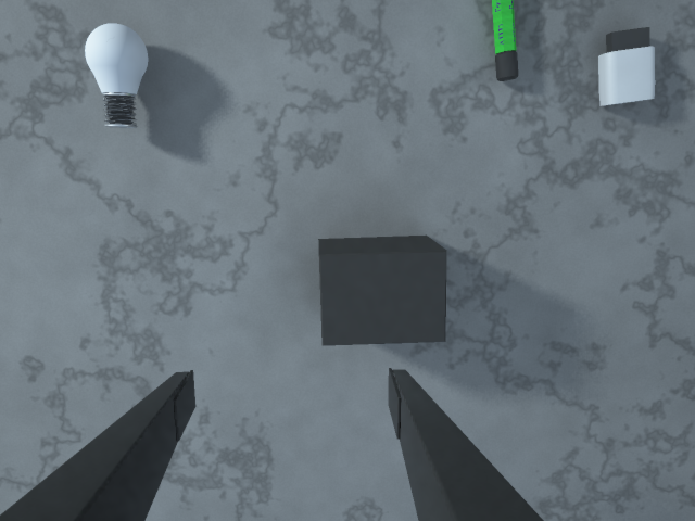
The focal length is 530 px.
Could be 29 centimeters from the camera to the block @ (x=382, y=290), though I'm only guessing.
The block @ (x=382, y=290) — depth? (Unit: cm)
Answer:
21.7 cm
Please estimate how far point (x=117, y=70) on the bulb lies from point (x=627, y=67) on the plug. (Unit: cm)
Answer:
21.6 cm
